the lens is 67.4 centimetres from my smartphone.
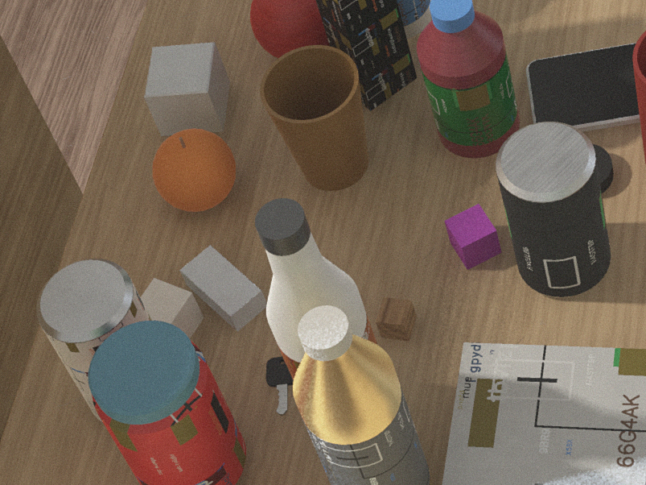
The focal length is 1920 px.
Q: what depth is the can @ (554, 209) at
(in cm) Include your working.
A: True size ≈ 6.5 cm
Opposite edges: (507, 220), (602, 199)
Apparent size = √((602 - 507)² + (220 - 199)²) = 97 px
Depth = focal length · true size / apparent size = 1920 · 6.5 / 97 = 128.7 cm
